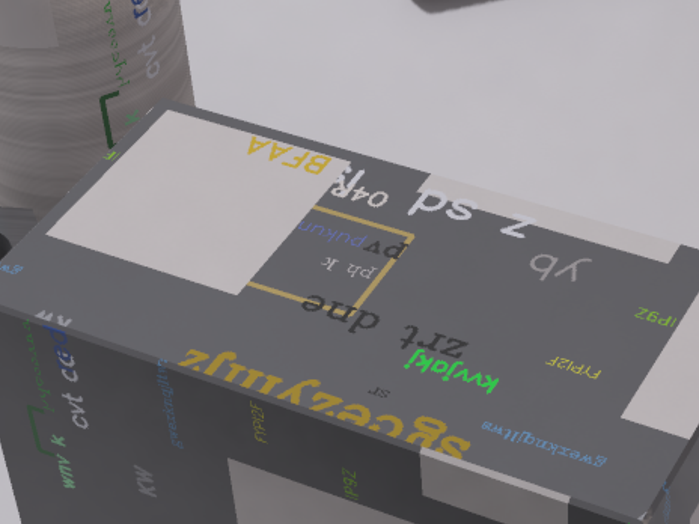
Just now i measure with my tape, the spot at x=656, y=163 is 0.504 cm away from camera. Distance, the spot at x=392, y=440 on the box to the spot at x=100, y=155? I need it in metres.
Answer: about 0.167 m
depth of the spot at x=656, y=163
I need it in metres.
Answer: That 0.504 cm doesn't fit this picture. I'd estimate 0.504 m.
